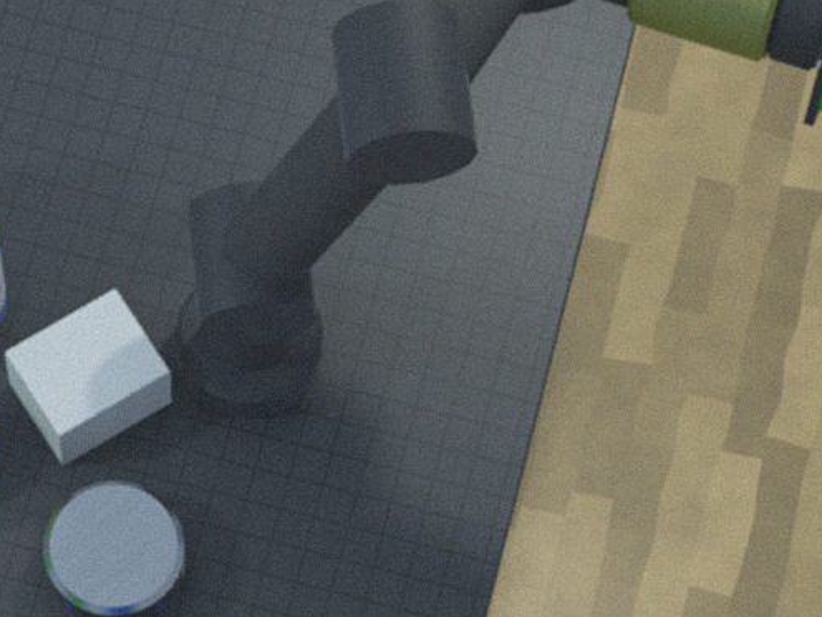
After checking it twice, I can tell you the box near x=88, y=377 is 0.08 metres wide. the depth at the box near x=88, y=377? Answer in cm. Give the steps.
Real span ≈ 8.0 cm, as given
Edges: (28, 411), (149, 341)
Span in pixels = √((149 − 28)² + (411 − 341)²) = 140 px
Focal length ≈ 3400 px
Distance = focal length × real span ÷ span in pixels = 3400 × 8.0 ÷ 140 = 194.3 cm
